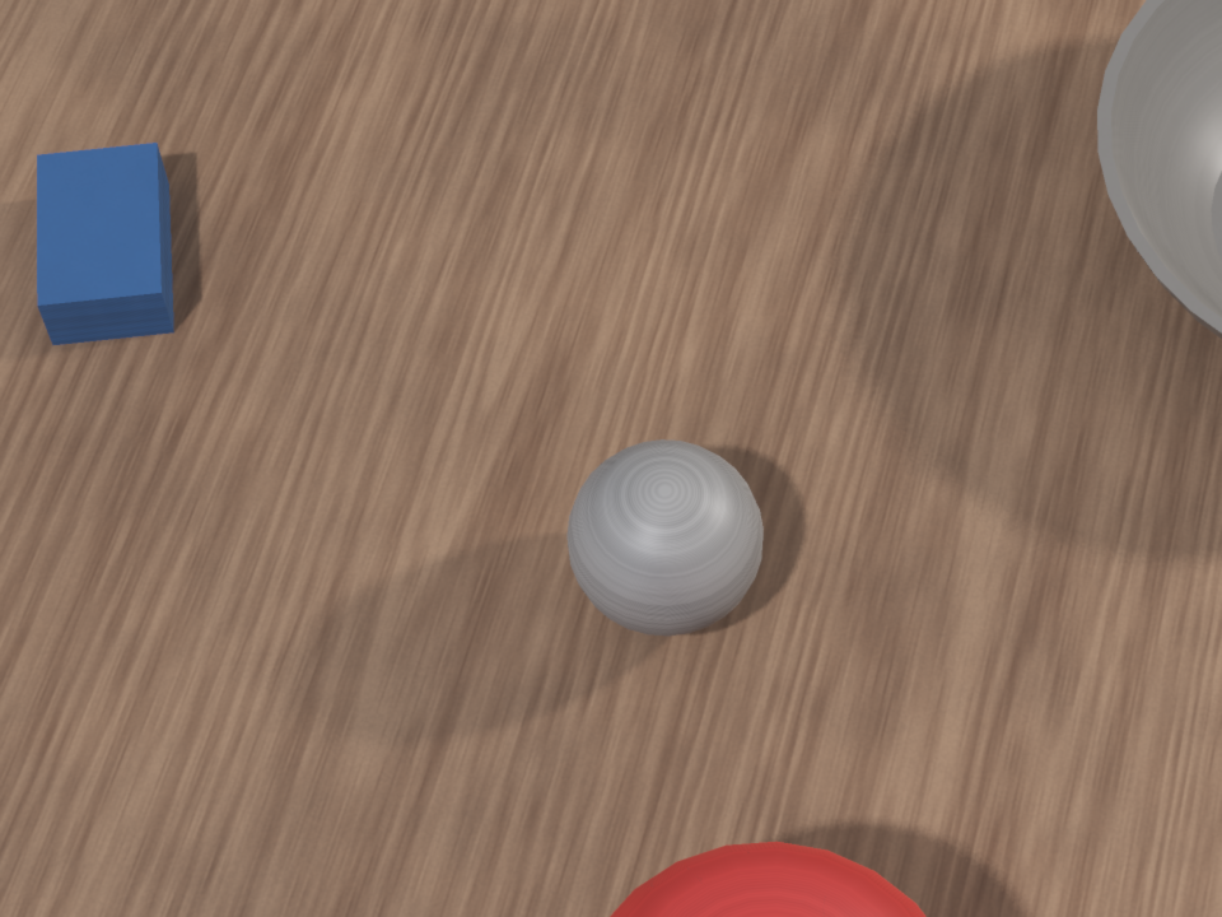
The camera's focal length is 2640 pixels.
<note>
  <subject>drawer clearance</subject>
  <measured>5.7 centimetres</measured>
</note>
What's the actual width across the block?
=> 2.9 centimetres
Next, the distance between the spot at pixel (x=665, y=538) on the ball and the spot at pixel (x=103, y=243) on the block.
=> 15.1 centimetres
